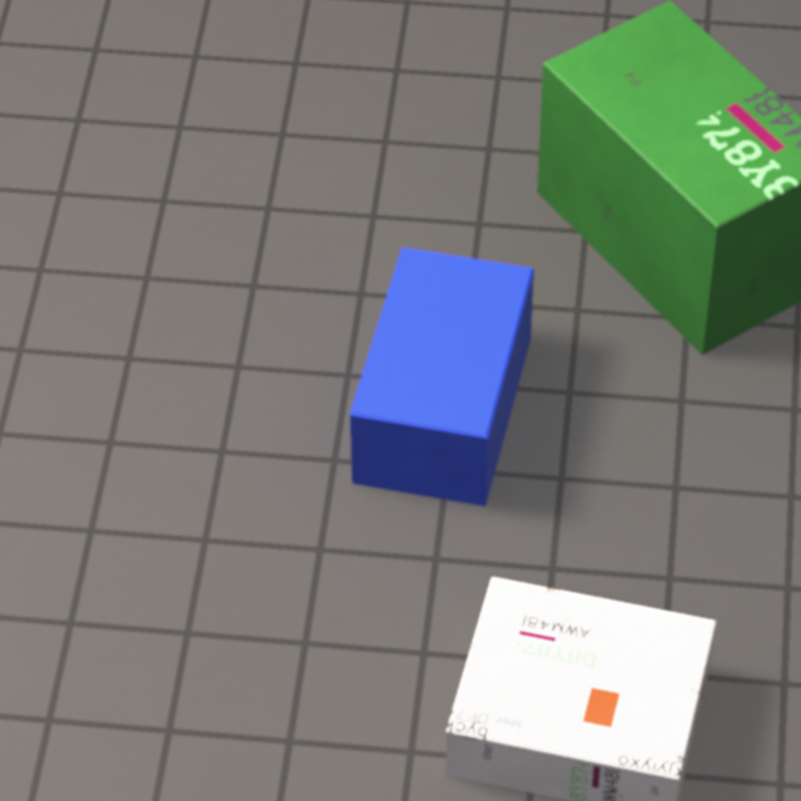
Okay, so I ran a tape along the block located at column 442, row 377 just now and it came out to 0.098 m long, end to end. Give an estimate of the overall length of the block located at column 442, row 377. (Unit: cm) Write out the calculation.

True size ≈ 9.8 cm, as given
No estimate is needed, so the answer is 9.8 cm.
